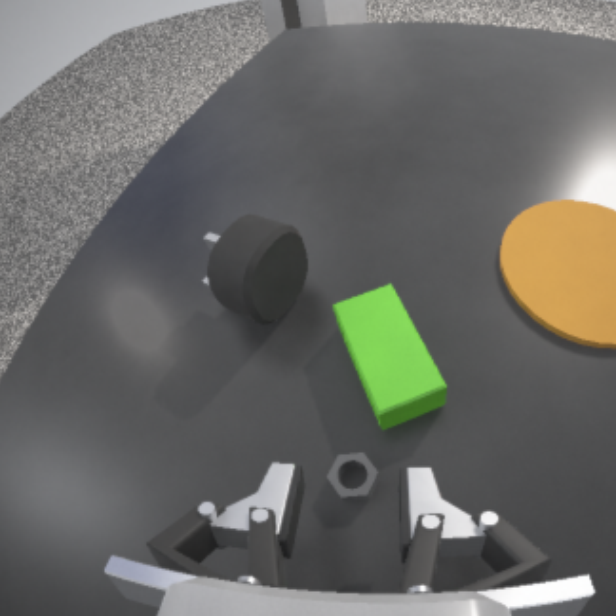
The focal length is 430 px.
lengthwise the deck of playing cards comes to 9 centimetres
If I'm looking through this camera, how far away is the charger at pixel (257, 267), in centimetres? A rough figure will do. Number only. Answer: 17
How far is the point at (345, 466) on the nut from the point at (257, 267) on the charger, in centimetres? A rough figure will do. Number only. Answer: 8
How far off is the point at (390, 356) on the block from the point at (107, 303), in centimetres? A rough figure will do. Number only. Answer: 17
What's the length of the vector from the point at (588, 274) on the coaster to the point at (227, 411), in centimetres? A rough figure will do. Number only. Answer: 18
